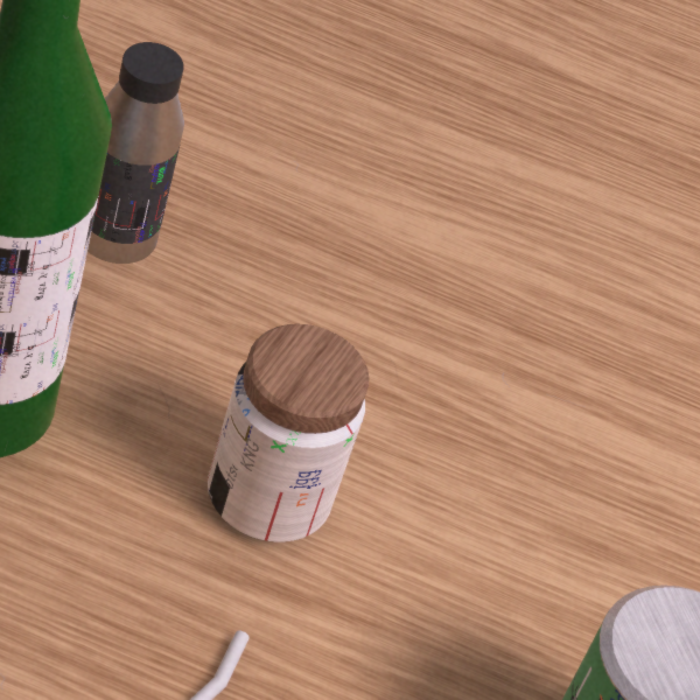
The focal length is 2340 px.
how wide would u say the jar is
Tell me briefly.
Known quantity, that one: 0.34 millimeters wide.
About 59 millimeters, going by the photo. Is 0.34 millimeters a typo?

